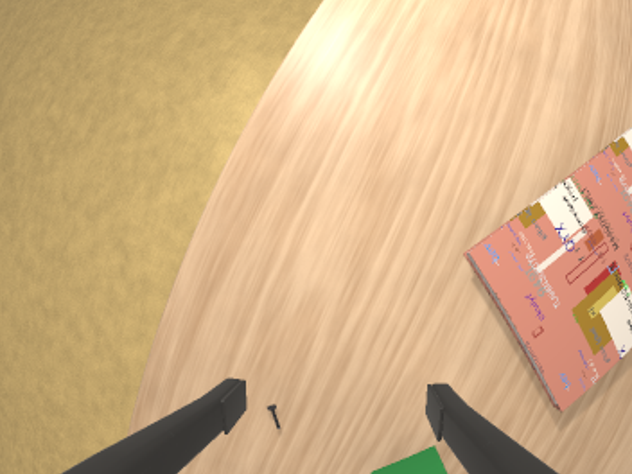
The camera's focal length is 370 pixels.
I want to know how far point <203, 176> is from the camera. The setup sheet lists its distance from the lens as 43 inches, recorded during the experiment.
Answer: 43 inches
